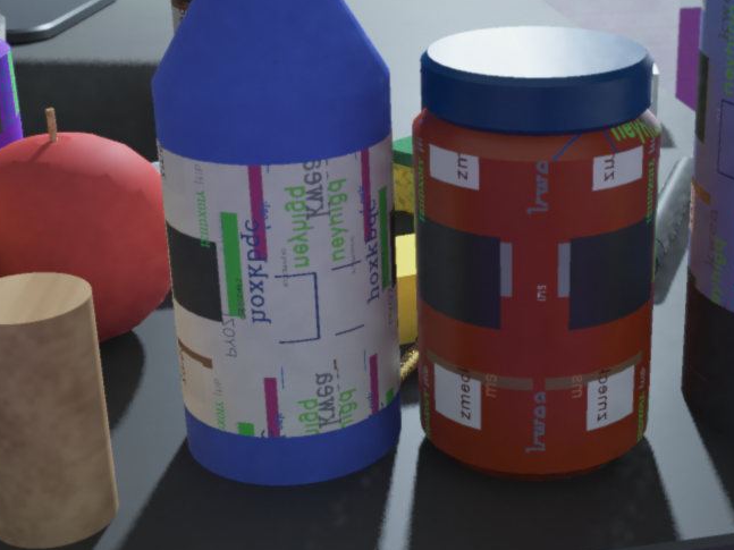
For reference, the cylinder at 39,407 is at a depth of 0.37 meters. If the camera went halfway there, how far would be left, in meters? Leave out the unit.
0.185

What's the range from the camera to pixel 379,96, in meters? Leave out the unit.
0.384

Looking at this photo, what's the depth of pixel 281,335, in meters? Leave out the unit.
0.391

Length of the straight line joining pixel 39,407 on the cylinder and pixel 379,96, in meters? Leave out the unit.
0.126

